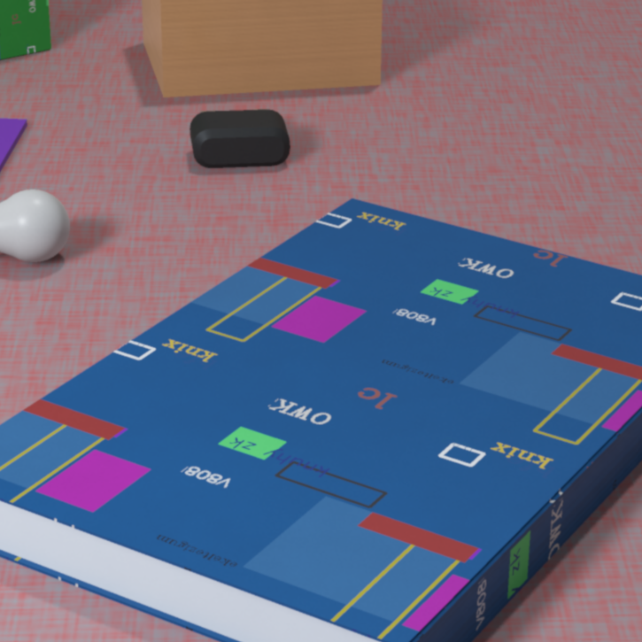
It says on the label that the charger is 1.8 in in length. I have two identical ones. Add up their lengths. 3.6 in.
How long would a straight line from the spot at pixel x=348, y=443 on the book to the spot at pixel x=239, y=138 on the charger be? 11.8 in.
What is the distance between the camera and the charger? 37.4 in.
